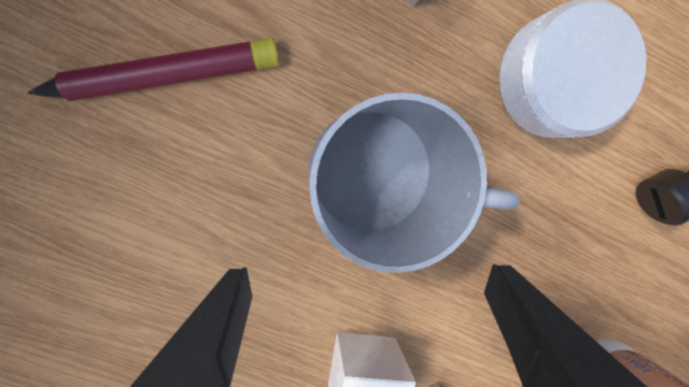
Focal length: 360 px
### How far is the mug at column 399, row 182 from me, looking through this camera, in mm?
251 mm

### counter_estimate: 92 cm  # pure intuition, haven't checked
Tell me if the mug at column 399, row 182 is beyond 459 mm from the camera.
Nope

